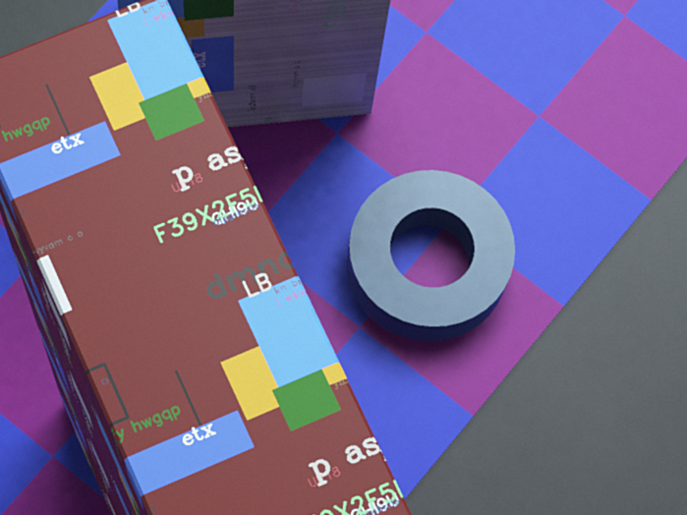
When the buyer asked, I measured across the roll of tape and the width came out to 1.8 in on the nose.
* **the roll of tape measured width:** 1.8 in.
